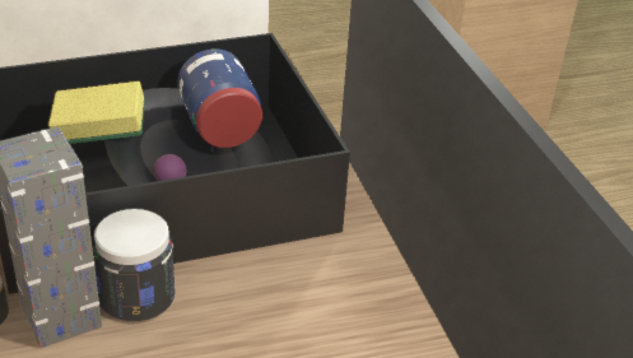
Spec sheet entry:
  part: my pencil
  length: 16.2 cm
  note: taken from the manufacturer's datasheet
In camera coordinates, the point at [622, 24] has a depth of 331.3 cm.
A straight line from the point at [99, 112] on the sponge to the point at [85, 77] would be 14.6 cm long.
